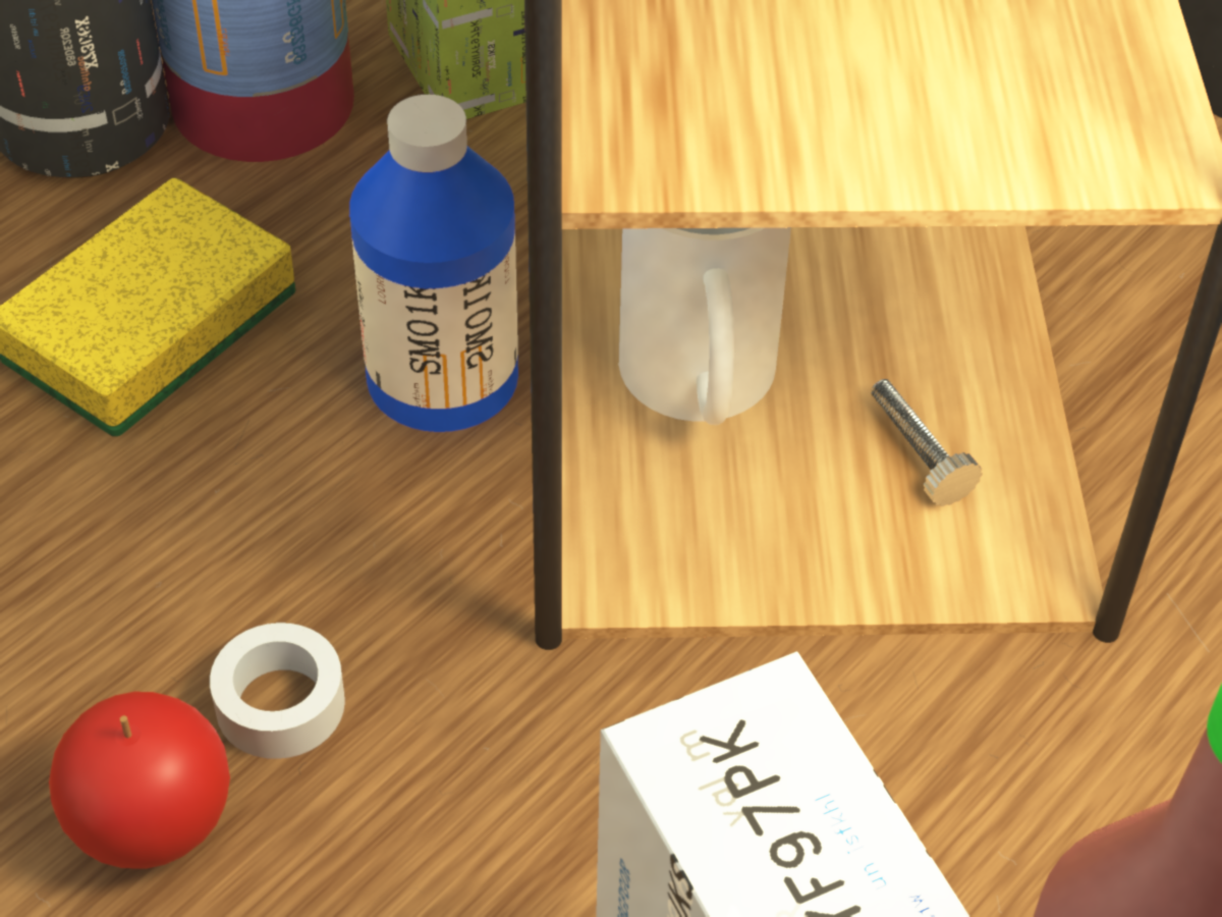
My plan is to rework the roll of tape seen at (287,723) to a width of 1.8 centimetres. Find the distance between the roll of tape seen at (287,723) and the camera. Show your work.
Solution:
Real size ~ 4.8 cm
Edges: (214, 705), (341, 676)
Apparent size = sqrt((341 - 214)**2 + (705 - 676)**2) = 130 px
Focal length ~ 2210 px
Depth = focal length * real size / apparent size = 2210 * 4.8 / 130 = 81.6 cm
